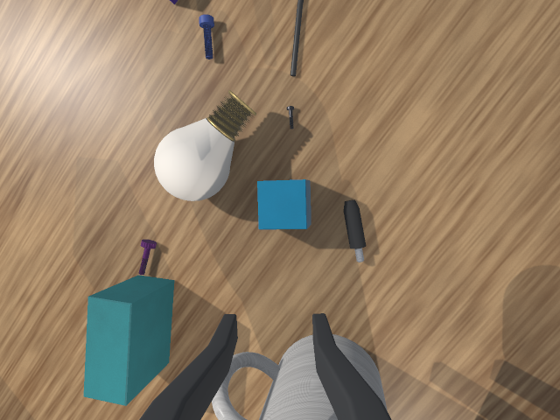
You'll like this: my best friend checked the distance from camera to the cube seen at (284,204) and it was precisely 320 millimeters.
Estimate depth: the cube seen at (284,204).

That's given as 320 millimeters.

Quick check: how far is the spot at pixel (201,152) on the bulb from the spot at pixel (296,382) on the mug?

Straight line: 211 millimeters.

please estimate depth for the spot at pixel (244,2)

That's 360 millimeters.

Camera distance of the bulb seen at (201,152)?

The depth is 311 millimeters.

